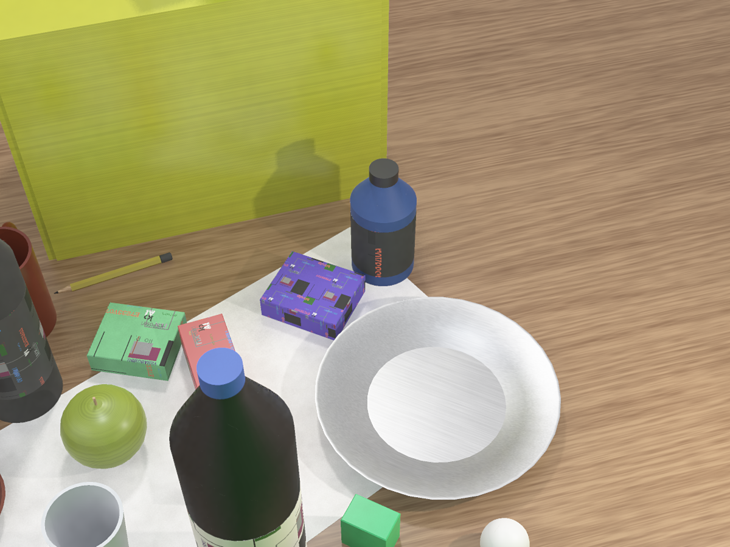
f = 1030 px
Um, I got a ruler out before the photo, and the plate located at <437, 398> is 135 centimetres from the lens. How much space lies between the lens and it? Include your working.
Depth = 135.0 cm (given)
Answer: 135.0 cm
